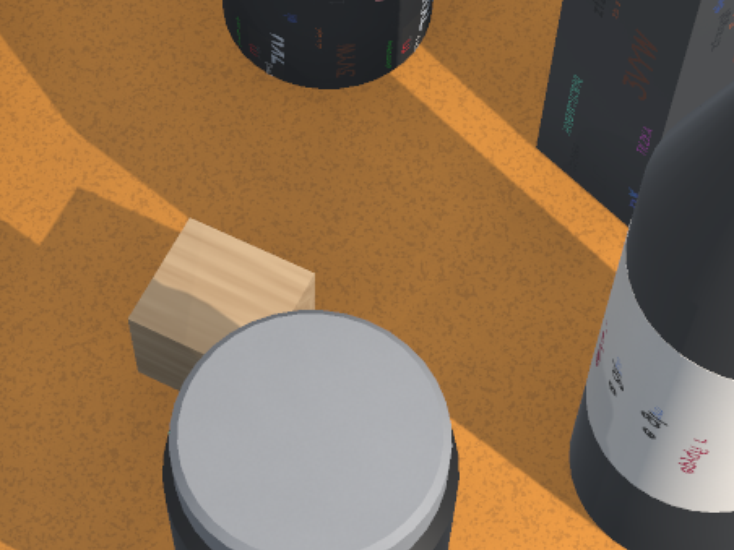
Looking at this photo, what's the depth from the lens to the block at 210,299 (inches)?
About 20.8 inches.
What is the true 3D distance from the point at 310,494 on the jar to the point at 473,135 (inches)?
About 7.3 inches.
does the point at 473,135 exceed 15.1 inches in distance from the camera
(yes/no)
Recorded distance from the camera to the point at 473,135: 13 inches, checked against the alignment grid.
No.
